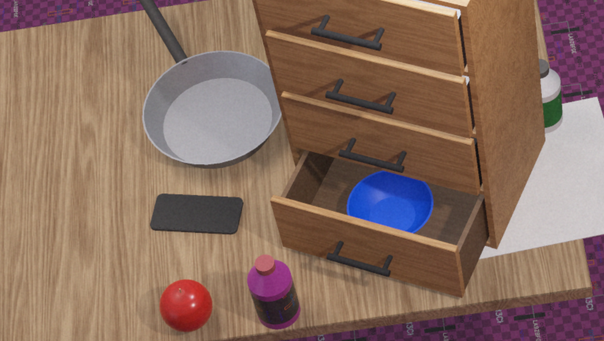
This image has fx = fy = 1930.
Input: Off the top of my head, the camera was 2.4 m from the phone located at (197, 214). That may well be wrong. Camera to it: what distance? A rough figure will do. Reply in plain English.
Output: The phone located at (197, 214) sits 3.1 m from the camera.
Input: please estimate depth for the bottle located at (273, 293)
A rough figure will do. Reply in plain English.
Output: The range from the camera to the bottle located at (273, 293) is 2.9 m.
